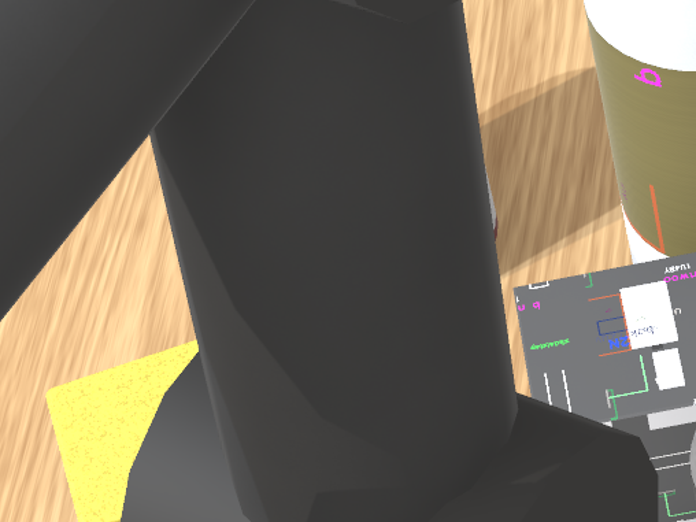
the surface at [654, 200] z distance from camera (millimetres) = 1020
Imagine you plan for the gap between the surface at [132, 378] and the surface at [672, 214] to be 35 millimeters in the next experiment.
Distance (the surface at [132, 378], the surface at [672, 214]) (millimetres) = 212
